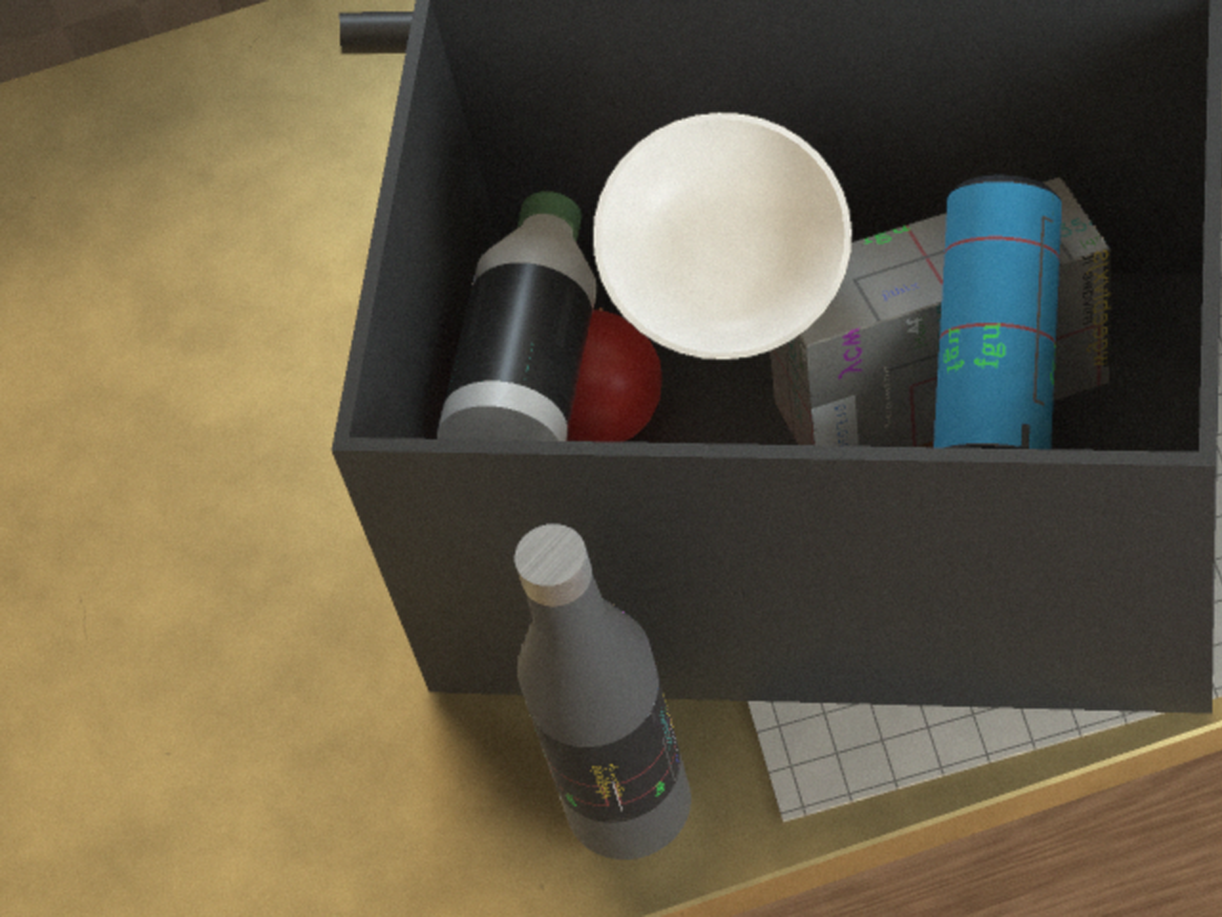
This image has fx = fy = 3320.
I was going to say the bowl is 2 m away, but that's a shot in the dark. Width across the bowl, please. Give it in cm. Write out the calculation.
Distance from the camera ≈ 152.4 cm
Edge pixels: (634, 148), (810, 323)
Size in pixels = √((810 − 634)² + (323 − 148)²) = 248 px
Real size = distance from the camera × size in pixels / focal length = 152.4 × 248 / 3320 = 11.4 cm
